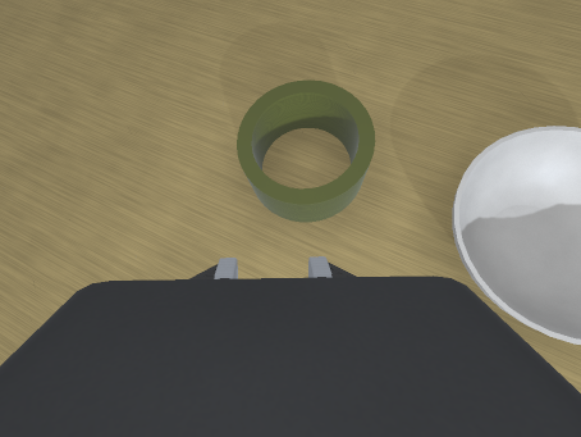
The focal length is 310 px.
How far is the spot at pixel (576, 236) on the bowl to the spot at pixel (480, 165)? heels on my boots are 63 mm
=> 90 mm
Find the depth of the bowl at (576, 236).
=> 232 mm
